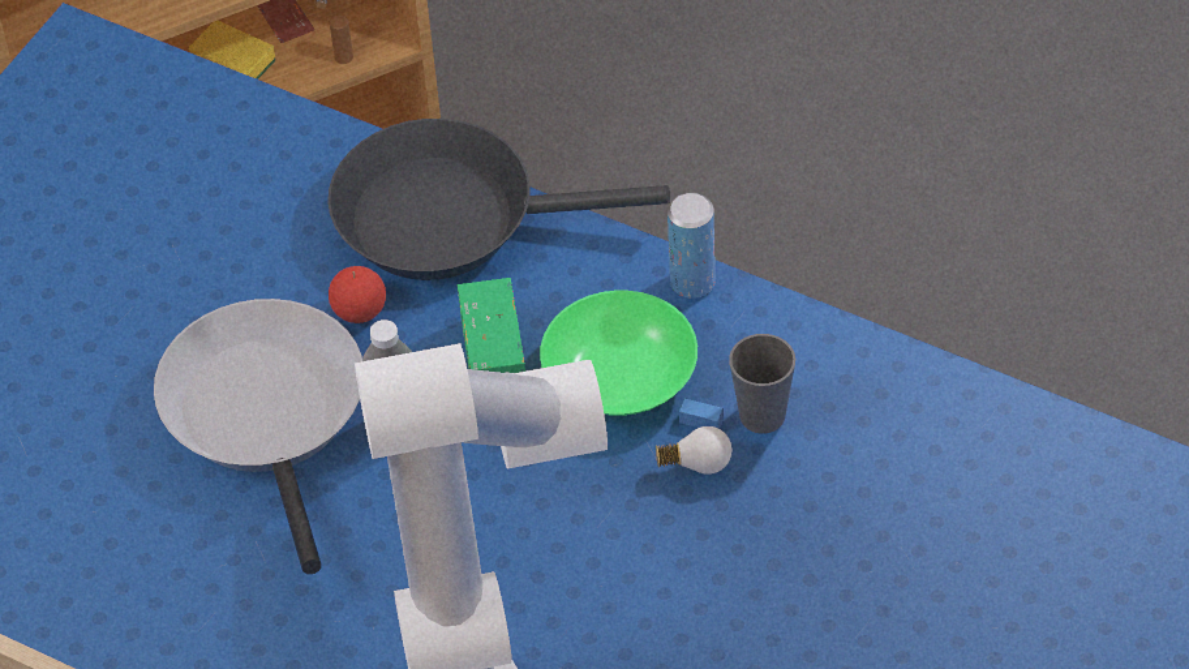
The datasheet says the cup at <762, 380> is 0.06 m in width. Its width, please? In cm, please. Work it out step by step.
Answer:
Real size = 6.0 cm (as stated)
Answer: 6.0 cm
